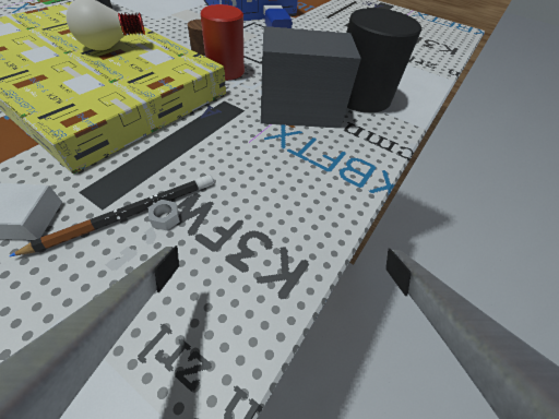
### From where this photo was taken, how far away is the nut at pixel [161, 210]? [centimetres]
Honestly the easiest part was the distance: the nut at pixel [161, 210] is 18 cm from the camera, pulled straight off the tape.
18 cm

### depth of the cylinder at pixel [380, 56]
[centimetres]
23.1 cm

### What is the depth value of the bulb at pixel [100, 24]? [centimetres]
23 cm

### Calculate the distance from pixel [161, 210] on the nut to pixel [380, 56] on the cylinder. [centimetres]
20.5 cm

